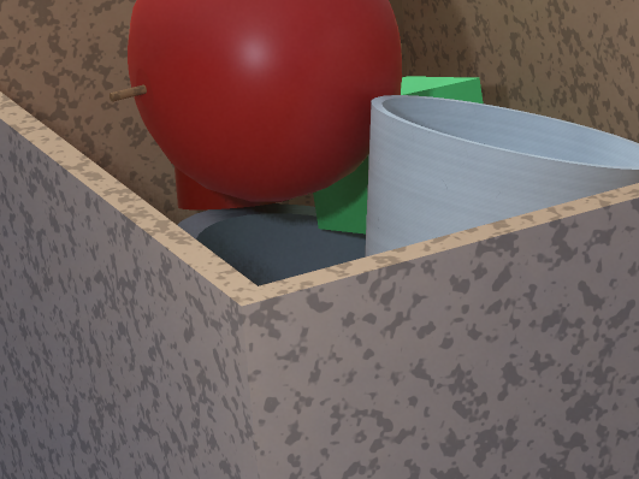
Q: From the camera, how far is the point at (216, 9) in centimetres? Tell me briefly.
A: Maybe 77.3 cm.
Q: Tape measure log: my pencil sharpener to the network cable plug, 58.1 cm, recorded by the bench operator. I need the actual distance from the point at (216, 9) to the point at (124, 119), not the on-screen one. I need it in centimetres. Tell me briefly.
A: approx 14.6 cm
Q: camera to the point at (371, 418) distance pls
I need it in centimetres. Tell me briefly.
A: Estimated at 63.1 cm.
